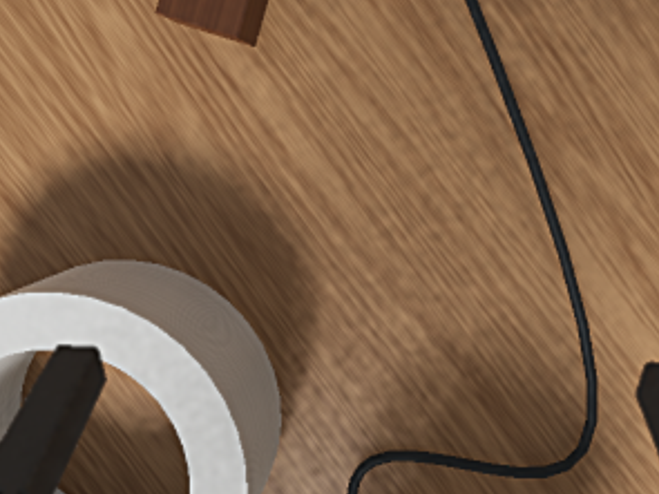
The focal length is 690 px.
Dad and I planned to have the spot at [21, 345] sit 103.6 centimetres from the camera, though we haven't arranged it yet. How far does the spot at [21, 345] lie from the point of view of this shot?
20.1 centimetres.
